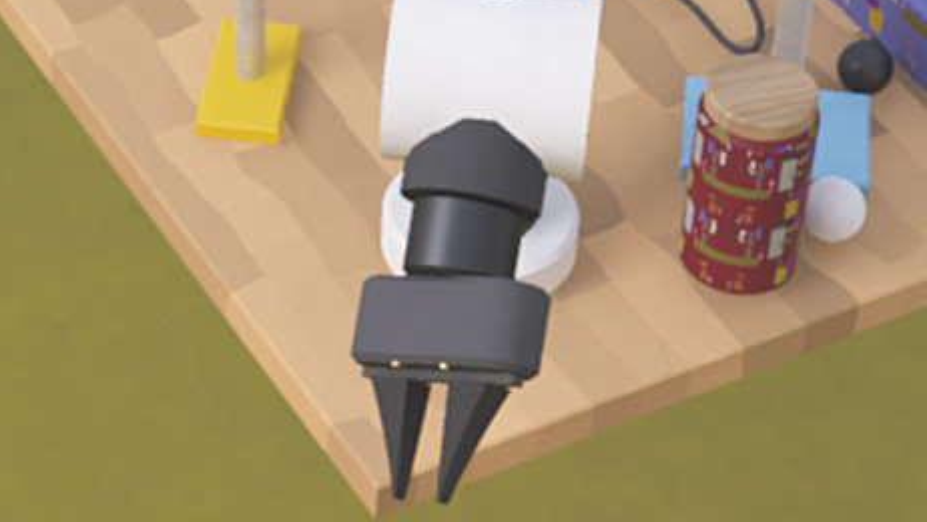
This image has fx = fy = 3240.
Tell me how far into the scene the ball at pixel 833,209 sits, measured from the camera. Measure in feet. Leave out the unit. 7
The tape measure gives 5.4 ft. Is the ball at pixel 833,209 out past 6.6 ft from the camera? nope
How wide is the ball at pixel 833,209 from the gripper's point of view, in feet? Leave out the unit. 0.1
